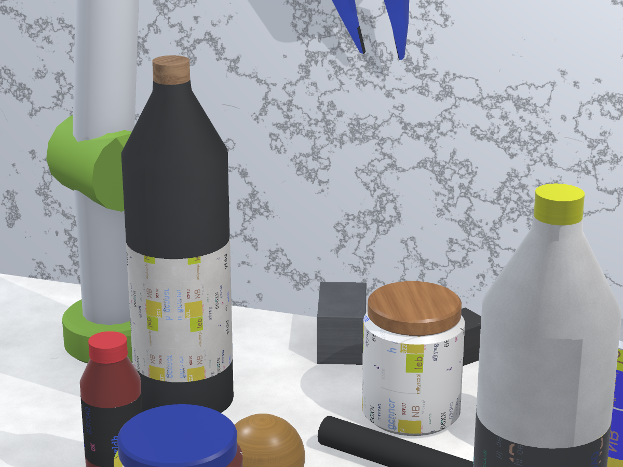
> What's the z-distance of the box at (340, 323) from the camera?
About 129.1 cm.
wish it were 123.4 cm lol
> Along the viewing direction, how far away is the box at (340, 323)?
About 129.1 cm.
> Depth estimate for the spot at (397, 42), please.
About 143.2 cm.
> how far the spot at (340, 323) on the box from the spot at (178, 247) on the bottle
About 21.1 cm.
